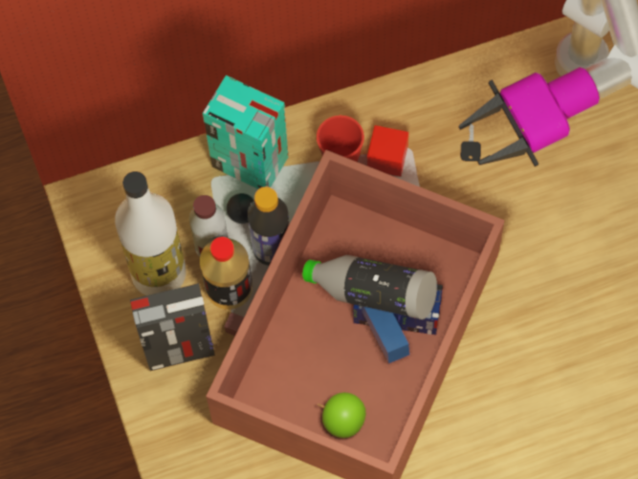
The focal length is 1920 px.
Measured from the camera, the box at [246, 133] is 2.55 m away.
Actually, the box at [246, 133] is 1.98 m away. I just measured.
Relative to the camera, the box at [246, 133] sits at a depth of 1.98 m.
